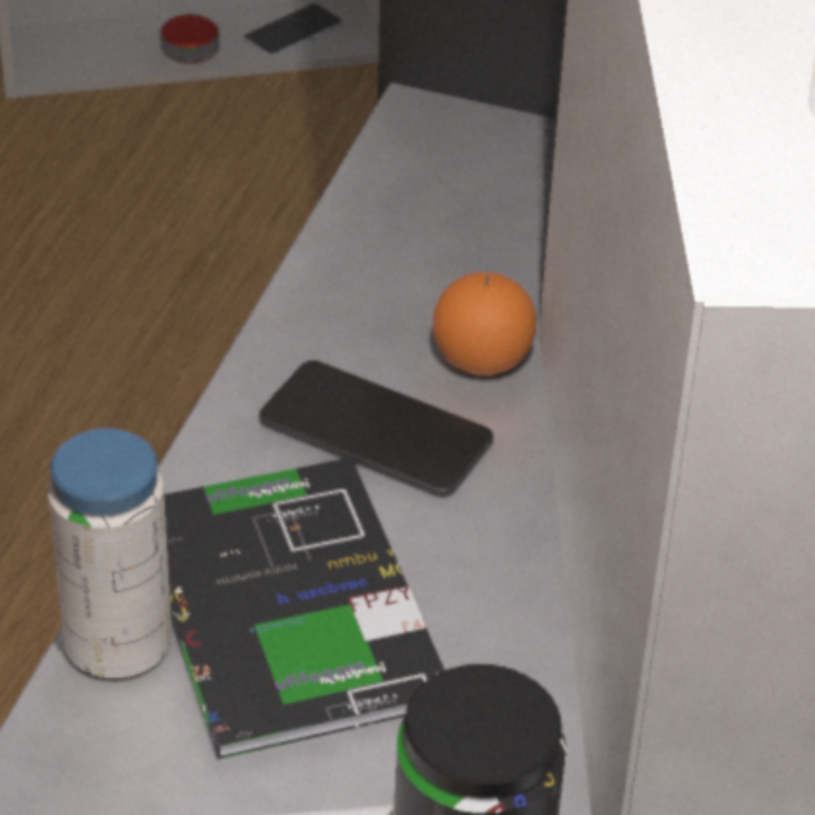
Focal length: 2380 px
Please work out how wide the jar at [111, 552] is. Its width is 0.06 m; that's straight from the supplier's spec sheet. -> 0.06 m
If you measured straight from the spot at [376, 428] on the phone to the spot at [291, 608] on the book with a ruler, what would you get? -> 0.17 m
